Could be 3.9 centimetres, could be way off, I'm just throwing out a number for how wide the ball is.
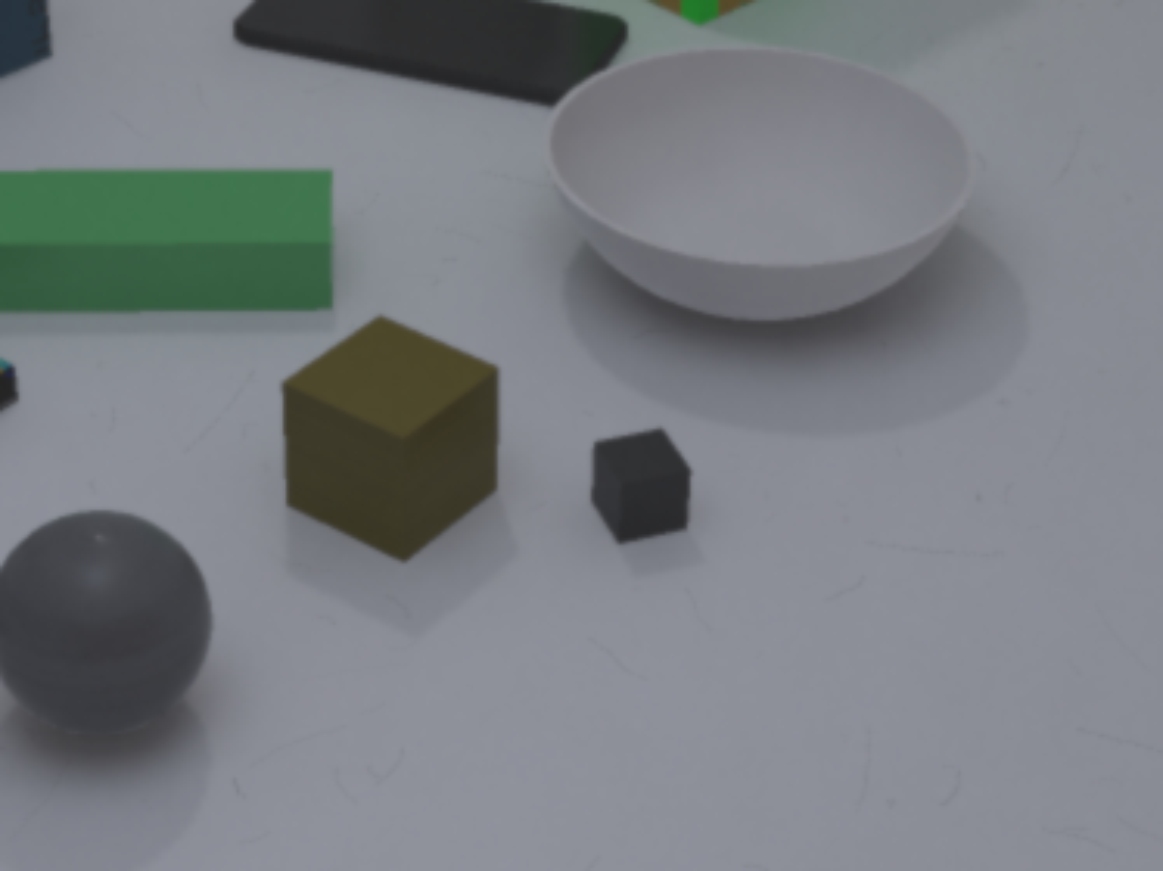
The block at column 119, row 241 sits 102.4 centimetres from the camera.
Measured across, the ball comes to 6.4 centimetres.
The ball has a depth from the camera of 81.1 centimetres.
